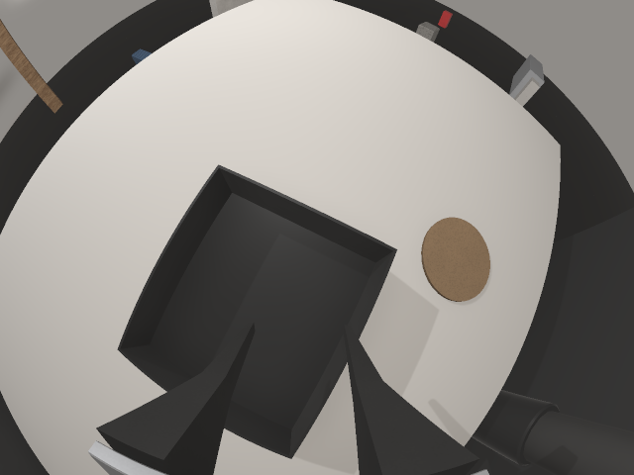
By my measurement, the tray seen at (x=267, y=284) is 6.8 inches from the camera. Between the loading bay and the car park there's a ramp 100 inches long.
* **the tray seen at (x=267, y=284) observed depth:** 6.8 inches
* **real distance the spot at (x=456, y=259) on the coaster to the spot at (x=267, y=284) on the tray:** 6 inches
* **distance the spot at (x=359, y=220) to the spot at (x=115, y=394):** 10.4 inches
